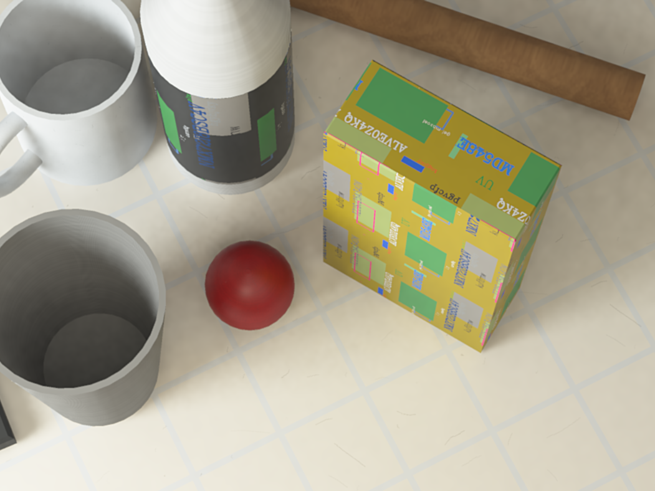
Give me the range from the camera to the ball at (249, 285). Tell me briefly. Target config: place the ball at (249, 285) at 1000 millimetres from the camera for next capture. The depth of the ball at (249, 285) is 868 millimetres.
